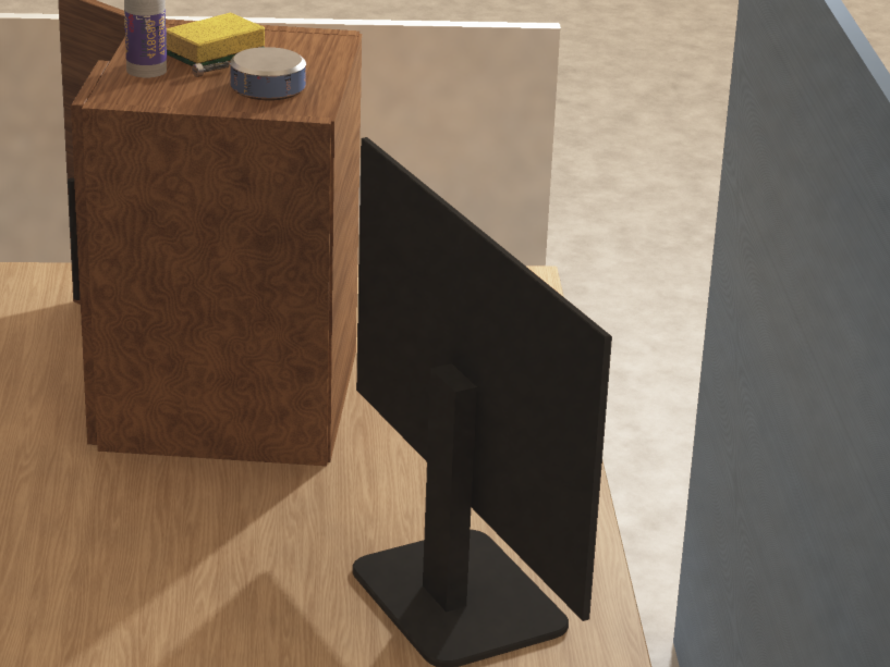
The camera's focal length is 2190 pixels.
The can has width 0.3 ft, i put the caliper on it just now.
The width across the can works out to 0.3 ft.
